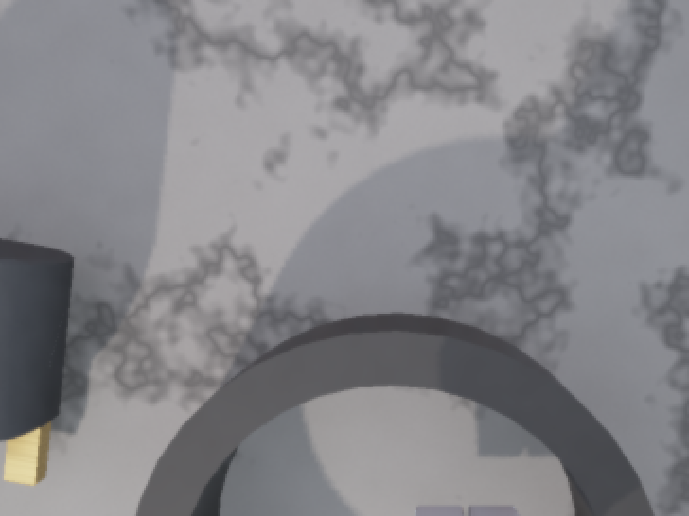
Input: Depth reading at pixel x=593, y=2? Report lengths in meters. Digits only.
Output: 0.121
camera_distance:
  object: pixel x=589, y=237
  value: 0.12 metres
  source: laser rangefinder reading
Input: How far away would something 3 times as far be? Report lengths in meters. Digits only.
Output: 0.36
